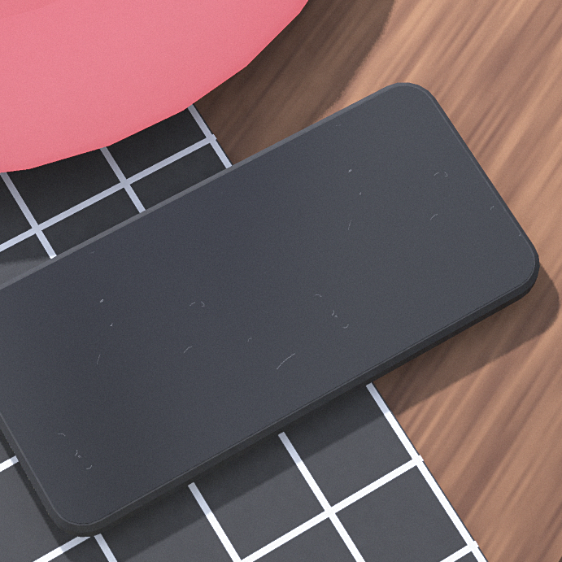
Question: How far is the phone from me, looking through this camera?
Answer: ~49.3cm

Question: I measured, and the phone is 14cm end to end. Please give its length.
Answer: 14cm

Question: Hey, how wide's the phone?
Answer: ~6.8cm

